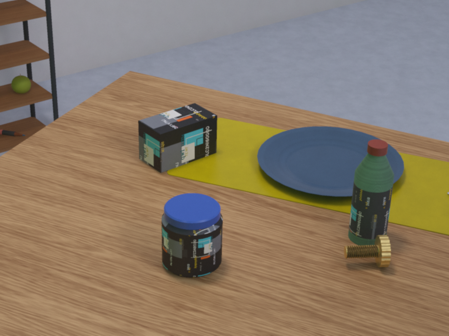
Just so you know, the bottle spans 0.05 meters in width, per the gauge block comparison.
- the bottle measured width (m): 0.05
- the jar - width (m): 0.07
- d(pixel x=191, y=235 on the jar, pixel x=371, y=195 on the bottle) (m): 0.24
